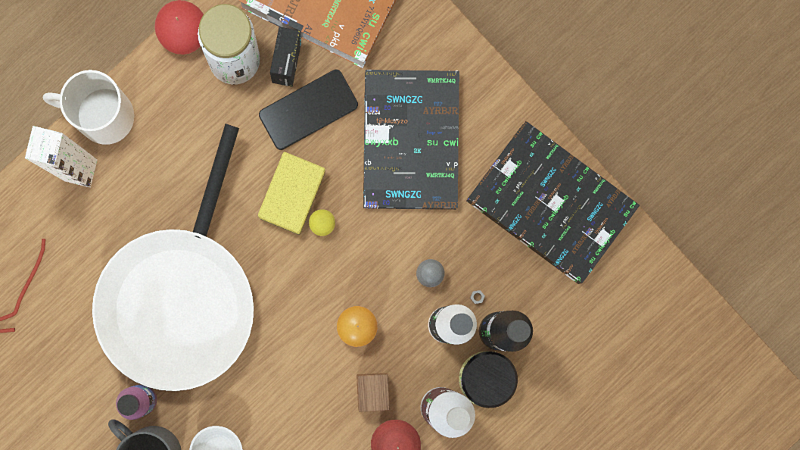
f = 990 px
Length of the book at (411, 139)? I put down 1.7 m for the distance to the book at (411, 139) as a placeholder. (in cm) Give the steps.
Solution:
Depth ≈ 149.6 cm
Edges: (410, 208), (412, 70)
Size in pixels = sqrt((412 - 410)^2 + (208 - 70)^2) = 138 px
True size = depth * size in pixels / focal length = 149.6 * 138 / 990 = 20.9 cm
